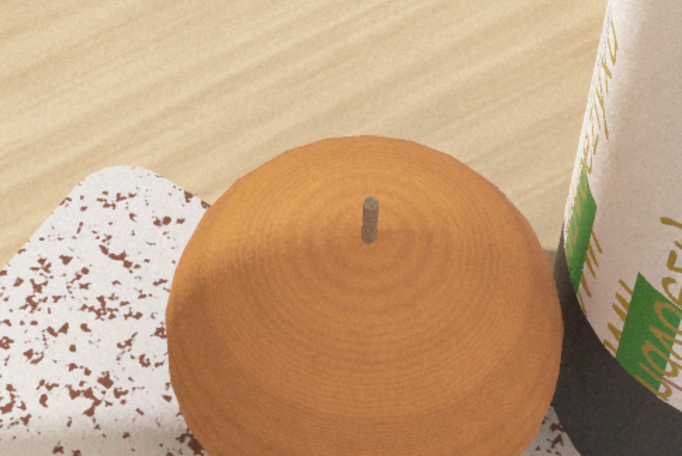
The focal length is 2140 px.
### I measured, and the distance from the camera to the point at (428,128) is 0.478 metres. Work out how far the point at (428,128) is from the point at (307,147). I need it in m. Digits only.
0.078

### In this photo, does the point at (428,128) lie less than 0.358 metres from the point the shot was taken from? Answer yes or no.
No.

